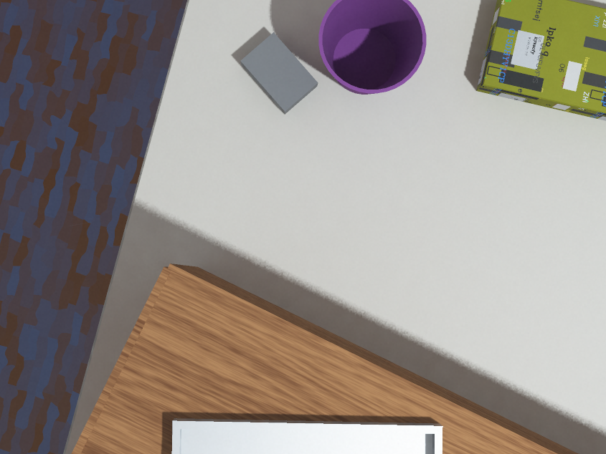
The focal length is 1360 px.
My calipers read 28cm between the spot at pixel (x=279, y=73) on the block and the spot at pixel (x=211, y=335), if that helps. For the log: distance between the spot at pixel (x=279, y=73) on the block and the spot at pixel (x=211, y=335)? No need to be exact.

28cm

